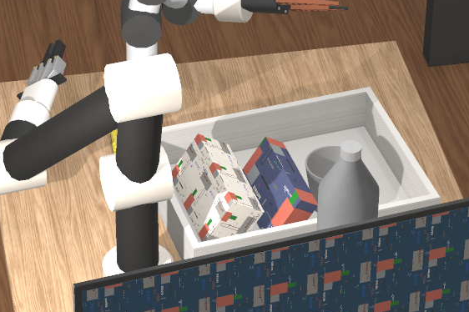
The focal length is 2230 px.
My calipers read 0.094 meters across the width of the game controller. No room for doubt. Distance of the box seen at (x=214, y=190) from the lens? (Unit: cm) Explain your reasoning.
Real size ~ 10.8 cm
Edges: (182, 203), (243, 173)
Apparent size = sqrt((243 - 182)**2 + (203 - 173)**2) = 68 px
Distance from the camera = focal length * real size / apparent size = 2230 * 10.8 / 68 = 354.2 cm
